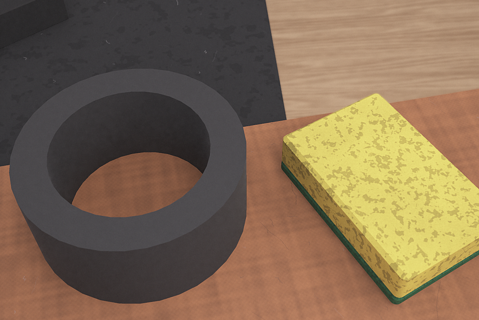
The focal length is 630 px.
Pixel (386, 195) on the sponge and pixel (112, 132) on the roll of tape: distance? Approximately 146 millimeters.
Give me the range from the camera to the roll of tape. Looks like 336 millimeters.
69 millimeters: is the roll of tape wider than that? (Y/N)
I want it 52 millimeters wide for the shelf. Y
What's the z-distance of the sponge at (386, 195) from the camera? Somewhere near 302 millimeters.
